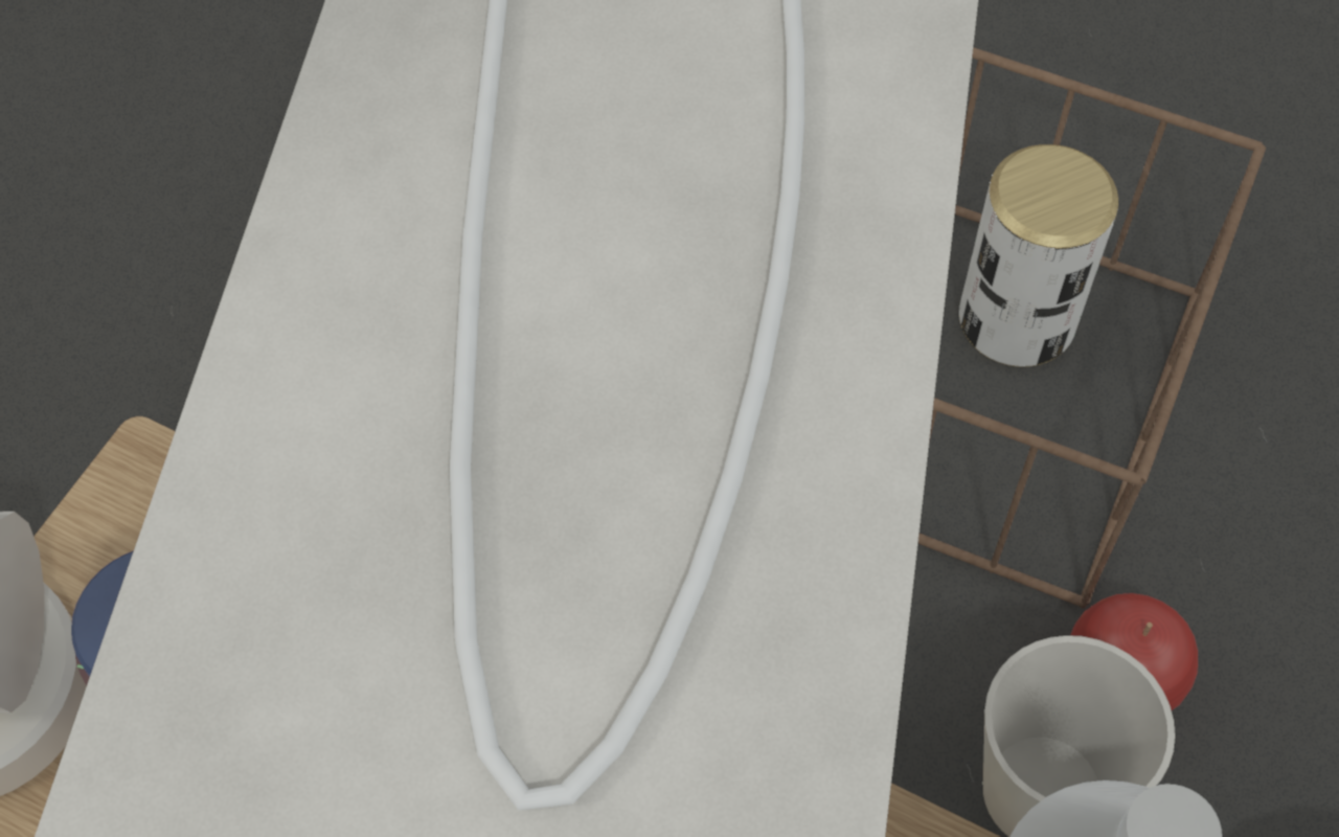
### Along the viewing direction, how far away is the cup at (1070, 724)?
91.8 cm.

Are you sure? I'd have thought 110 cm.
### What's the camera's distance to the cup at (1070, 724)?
91.8 cm.

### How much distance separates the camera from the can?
95.3 cm.

